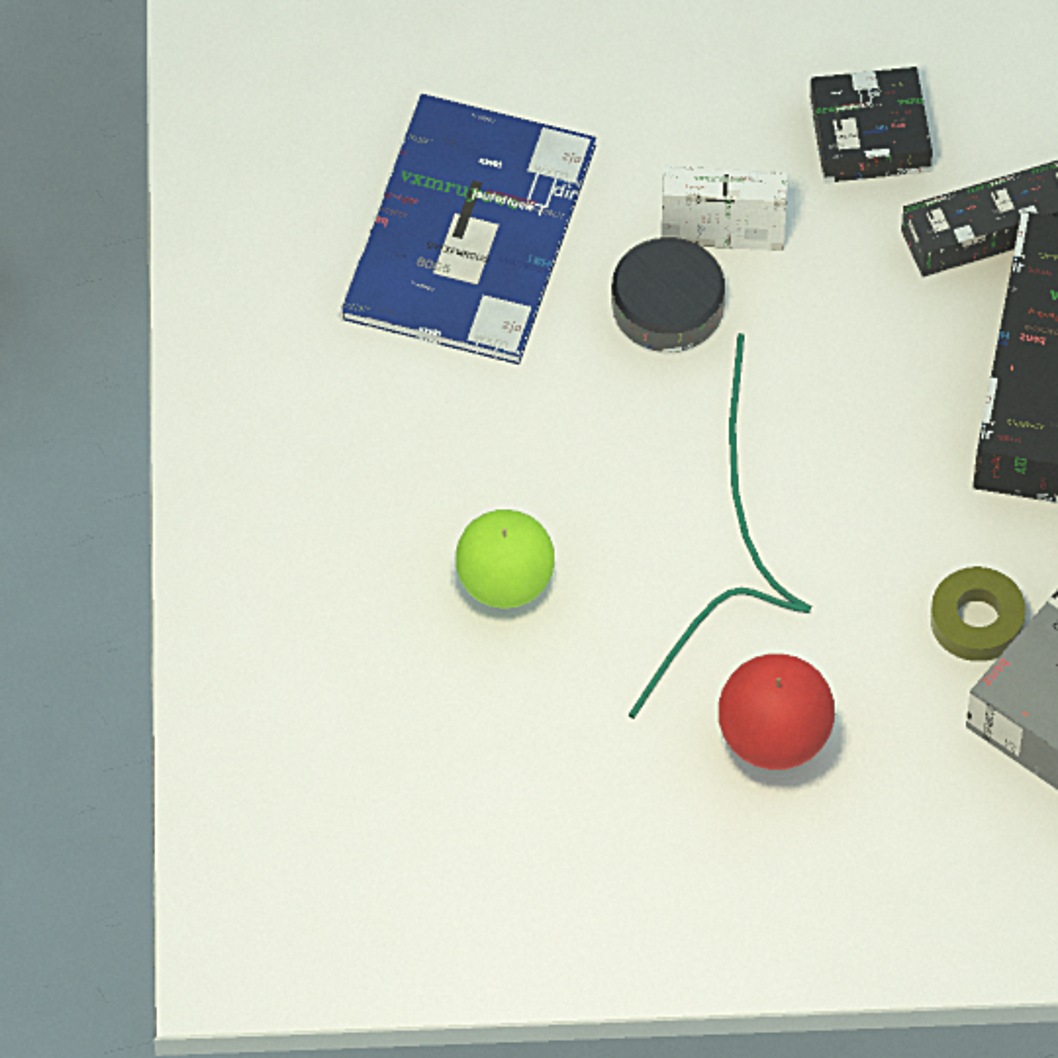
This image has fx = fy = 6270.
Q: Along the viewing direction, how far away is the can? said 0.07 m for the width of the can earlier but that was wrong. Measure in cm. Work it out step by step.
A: Actual size: about 8.3 cm
Opposite edges: (612, 294), (723, 294)
Size in pixels = 723 - 612 = 111 px
Depth = focal length * actual size / size in pixels = 6270 * 8.3 / 111 = 468.8 cm
